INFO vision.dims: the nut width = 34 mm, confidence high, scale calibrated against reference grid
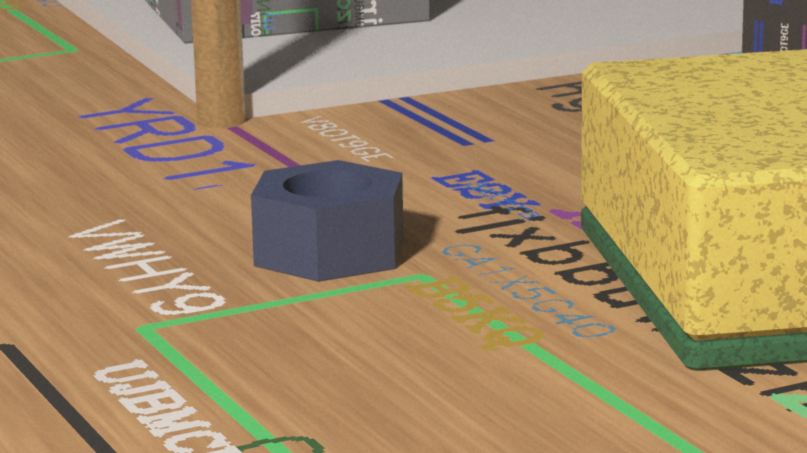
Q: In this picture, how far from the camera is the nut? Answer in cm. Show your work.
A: Physical size = 3.4 cm (as stated)
Opposite edges: (252, 223), (402, 217)
Size in the image = sqrt((402 - 252)^2 + (223 - 217)^2) = 150 px
Focal length ≈ 2330 px
Depth = focal length * physical size / size in the image = 2330 * 3.4 / 150 = 52.8 cm
